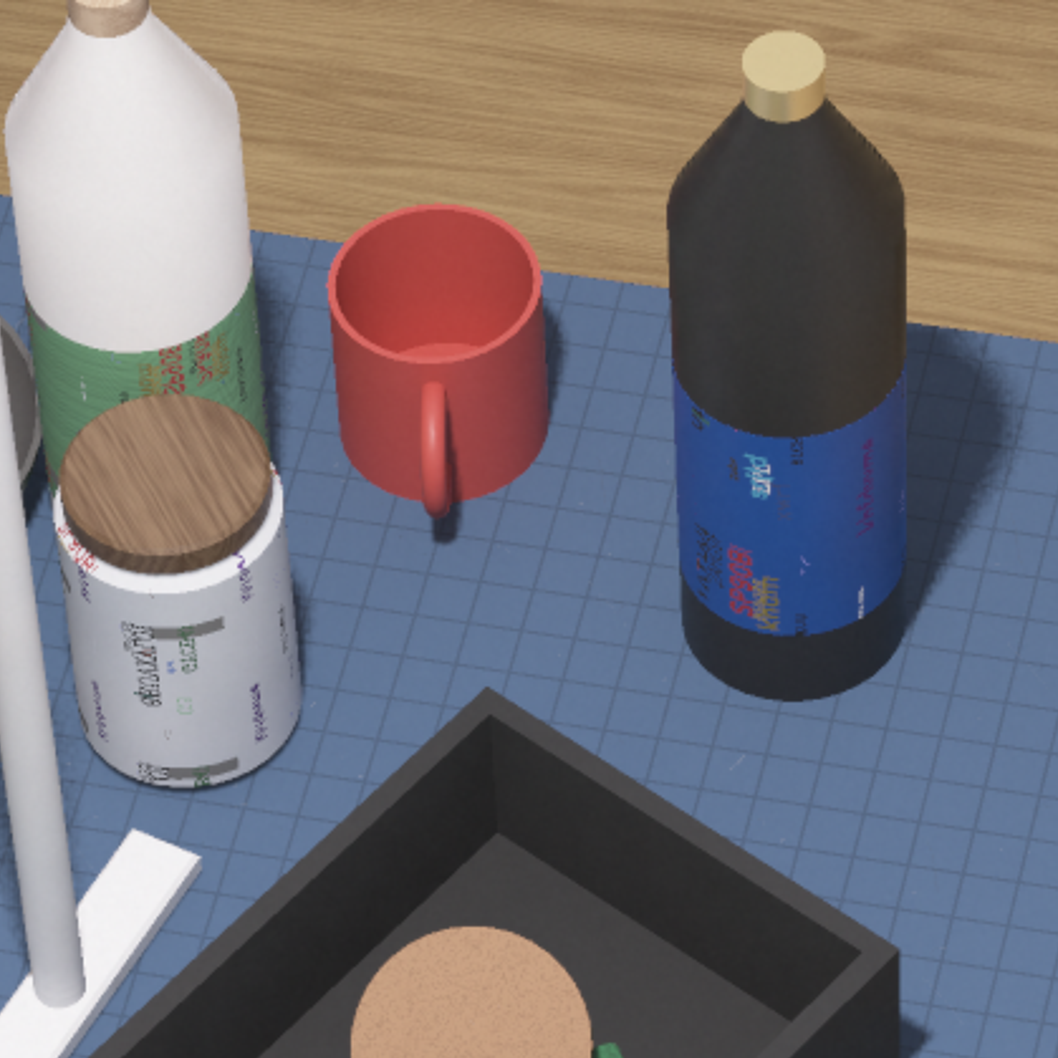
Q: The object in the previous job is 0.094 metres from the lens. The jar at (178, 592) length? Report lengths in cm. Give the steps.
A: Distance ≈ 320.8 cm
Edges: (154, 395), (203, 783)
Span in the image = sqrt((203 - 154)^2 + (783 - 395)^2) = 391 px
Focal length ≈ 8420 px
True span = distance * span in the image / focal length = 320.8 * 391 / 8420 = 14.9 cm
